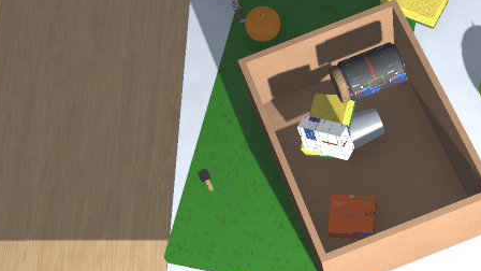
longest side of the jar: 0.4 feet
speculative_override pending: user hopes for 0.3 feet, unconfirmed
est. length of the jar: 0.4 feet
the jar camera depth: 5.9 feet
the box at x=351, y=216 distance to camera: 6 feet
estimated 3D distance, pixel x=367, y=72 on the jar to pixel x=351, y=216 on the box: 0.8 feet
